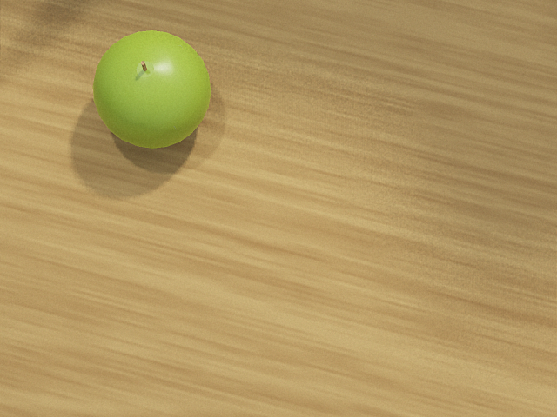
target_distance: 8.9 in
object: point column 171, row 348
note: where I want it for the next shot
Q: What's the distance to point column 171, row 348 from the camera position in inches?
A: 25.2 in
